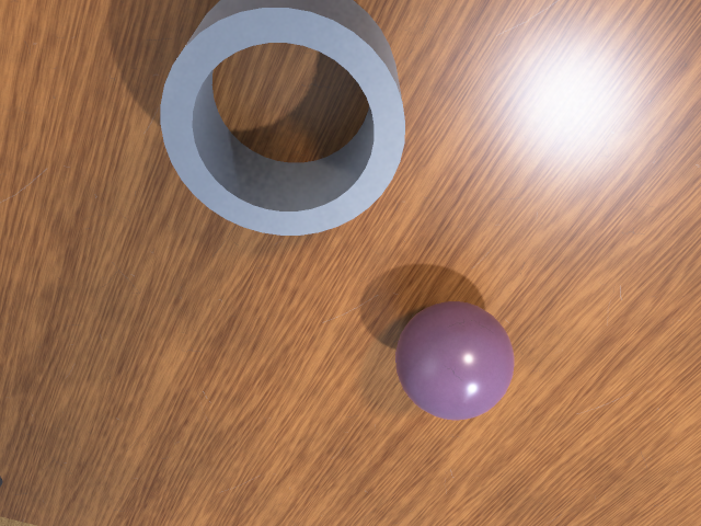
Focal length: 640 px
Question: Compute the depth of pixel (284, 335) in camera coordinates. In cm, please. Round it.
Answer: about 40 cm

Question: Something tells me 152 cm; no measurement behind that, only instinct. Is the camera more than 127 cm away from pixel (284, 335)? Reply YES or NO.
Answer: NO

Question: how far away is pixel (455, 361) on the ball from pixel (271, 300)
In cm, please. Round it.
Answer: about 12 cm

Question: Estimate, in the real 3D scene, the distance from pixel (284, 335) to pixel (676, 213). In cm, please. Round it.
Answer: about 24 cm

